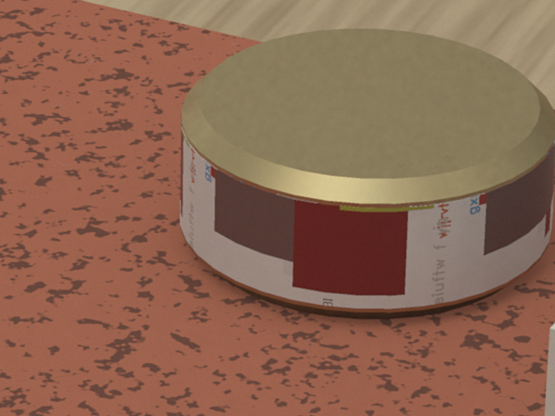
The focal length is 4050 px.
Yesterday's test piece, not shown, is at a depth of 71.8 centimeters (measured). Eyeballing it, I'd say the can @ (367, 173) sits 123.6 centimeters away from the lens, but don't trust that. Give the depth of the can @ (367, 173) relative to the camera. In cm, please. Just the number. 88.2
